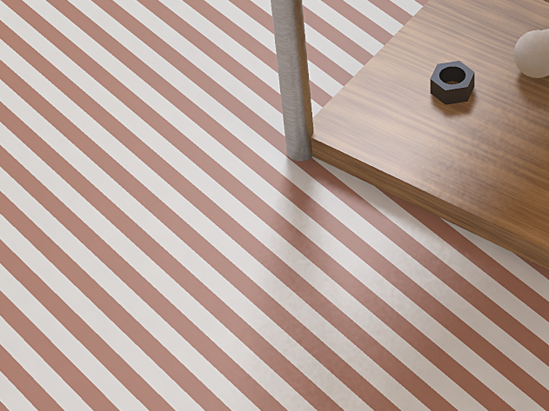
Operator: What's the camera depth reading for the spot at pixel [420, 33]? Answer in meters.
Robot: Looks like 0.731 meters.
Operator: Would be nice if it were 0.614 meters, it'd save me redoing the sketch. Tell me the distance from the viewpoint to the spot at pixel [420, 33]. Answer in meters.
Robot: Estimated at 0.731 meters.
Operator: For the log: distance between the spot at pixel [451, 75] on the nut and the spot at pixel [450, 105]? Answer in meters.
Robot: 0.015 meters
